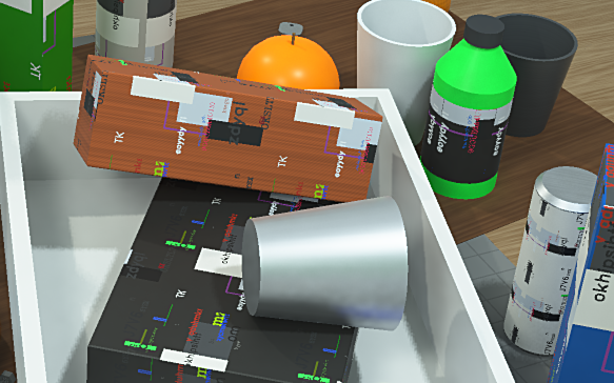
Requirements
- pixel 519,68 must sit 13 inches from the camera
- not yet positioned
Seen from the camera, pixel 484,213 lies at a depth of 53 inches.
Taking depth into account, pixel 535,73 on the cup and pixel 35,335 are 21 inches apart.
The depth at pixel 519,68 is 55 inches.
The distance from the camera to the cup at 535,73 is 55 inches.
